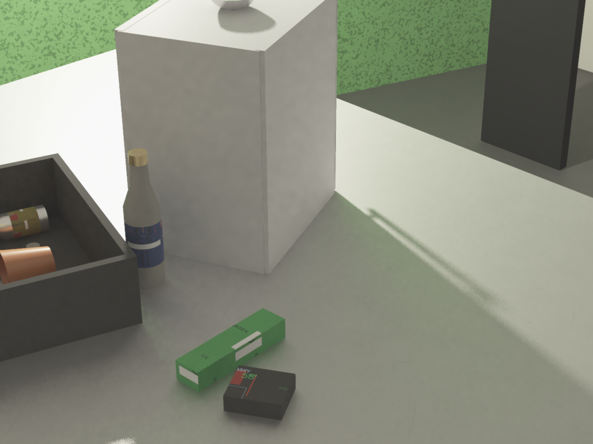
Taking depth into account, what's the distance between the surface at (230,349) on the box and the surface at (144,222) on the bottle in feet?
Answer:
That's roughly 0.9 feet.
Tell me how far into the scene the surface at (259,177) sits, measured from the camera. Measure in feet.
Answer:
About 6.2 feet.
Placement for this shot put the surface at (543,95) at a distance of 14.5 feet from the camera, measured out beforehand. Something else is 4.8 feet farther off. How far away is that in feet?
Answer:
Going by the figure you gave, it's 19.3 feet.
